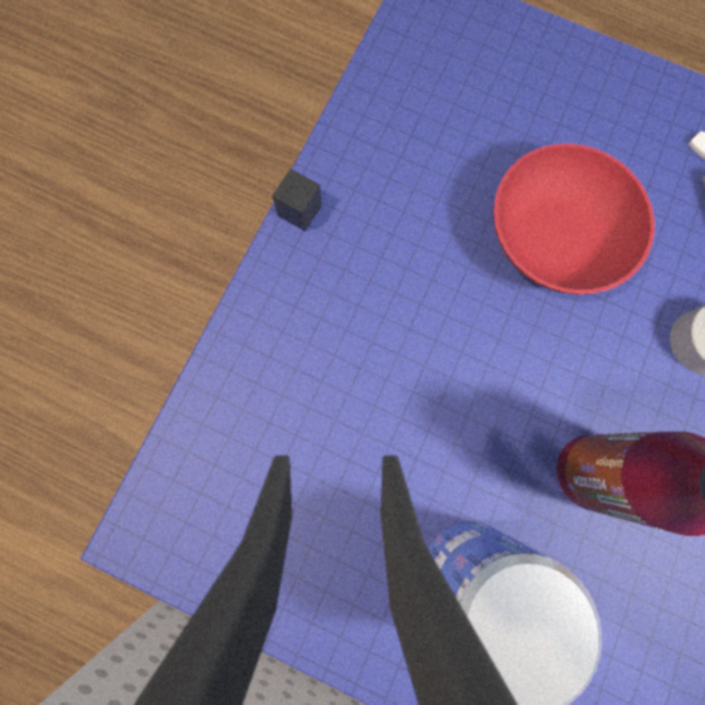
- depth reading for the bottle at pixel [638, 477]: 26 cm
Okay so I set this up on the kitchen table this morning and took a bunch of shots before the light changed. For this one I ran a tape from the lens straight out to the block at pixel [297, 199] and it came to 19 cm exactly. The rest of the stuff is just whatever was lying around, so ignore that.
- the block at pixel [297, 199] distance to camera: 19 cm
